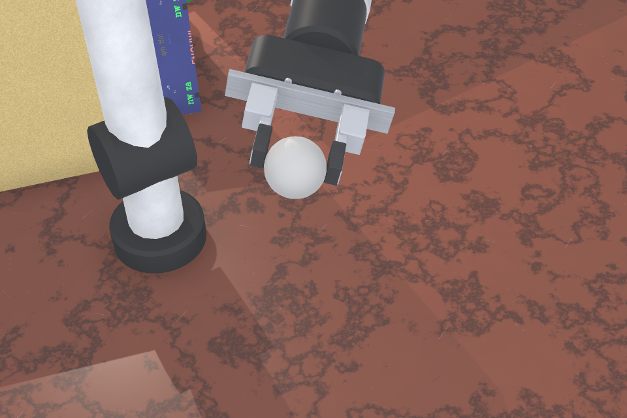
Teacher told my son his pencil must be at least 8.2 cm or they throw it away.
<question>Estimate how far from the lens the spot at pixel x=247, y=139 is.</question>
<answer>Maybe 122.4 cm.</answer>
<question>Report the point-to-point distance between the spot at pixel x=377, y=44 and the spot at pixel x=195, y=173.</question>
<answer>That's roughly 32.4 cm.</answer>
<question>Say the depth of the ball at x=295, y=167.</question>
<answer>The camera is 62.8 cm from the ball at x=295, y=167.</answer>
